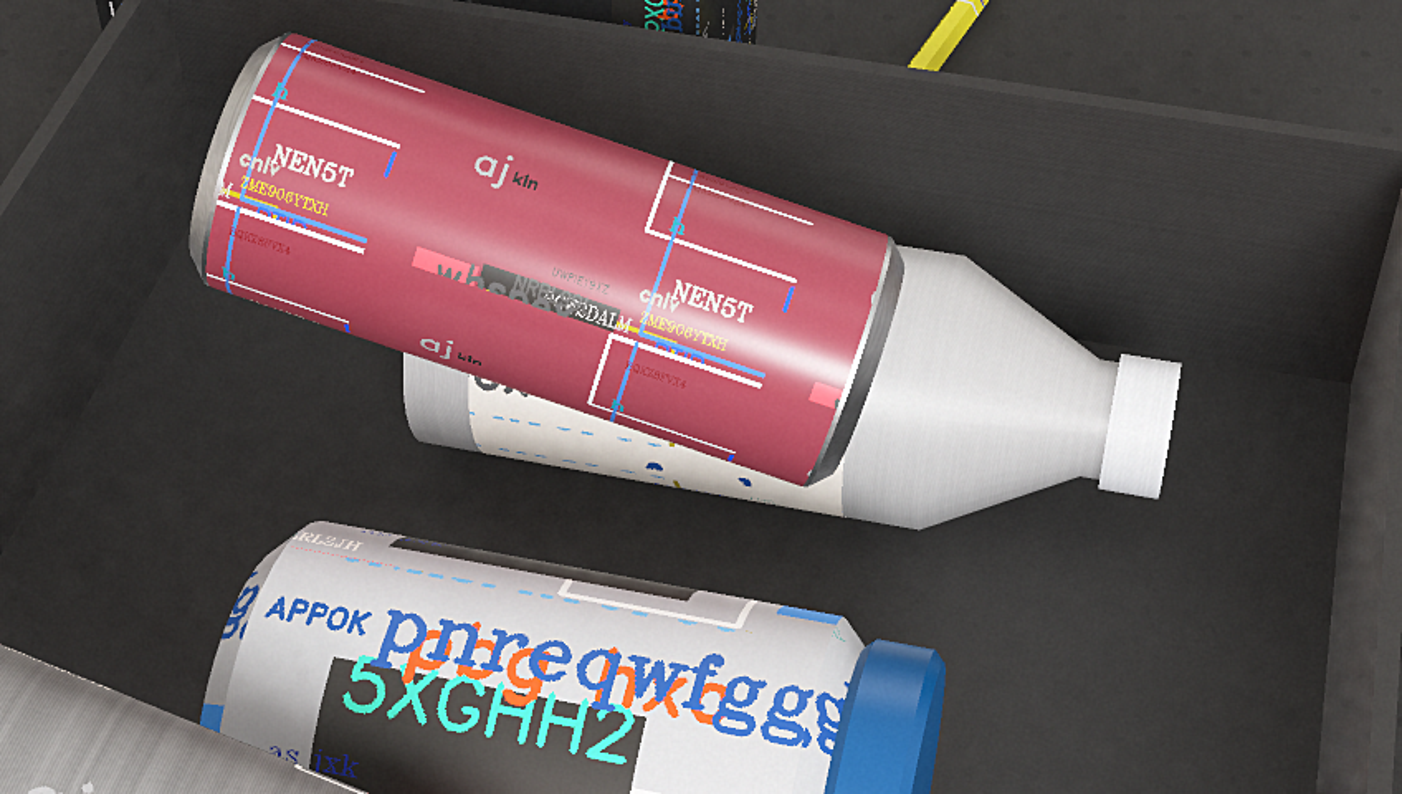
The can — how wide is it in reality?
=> It measures about 2 inches.
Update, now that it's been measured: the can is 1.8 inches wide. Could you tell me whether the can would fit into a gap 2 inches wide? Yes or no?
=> yes
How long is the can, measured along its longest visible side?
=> It's 4.6 inches long.
